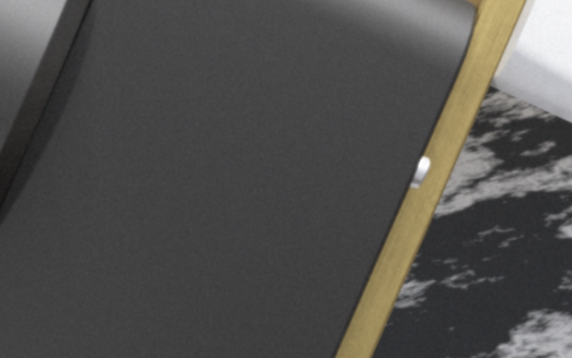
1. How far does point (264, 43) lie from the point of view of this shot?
35.7 cm.
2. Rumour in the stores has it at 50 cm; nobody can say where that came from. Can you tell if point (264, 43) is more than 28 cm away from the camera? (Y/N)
Y.
